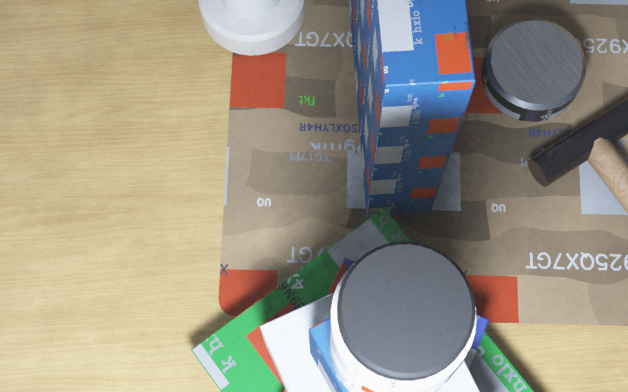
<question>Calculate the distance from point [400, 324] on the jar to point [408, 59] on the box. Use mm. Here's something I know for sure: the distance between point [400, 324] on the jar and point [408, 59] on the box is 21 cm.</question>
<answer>210</answer>
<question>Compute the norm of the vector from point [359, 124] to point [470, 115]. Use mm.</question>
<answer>113</answer>
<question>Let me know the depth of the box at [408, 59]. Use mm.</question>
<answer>732</answer>
